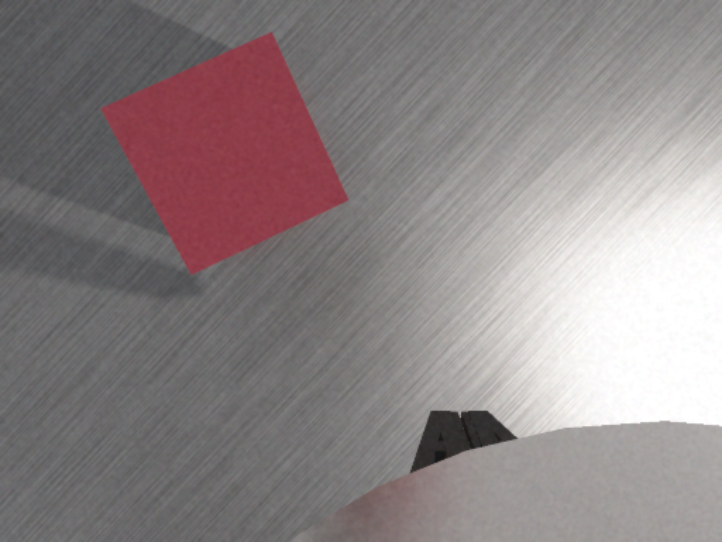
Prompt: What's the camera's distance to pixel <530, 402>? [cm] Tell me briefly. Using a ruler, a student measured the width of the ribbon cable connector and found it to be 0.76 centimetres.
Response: The depth is 15.7 centimetres.

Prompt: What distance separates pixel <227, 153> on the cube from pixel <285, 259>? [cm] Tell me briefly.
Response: Straight line: 4.3 centimetres.

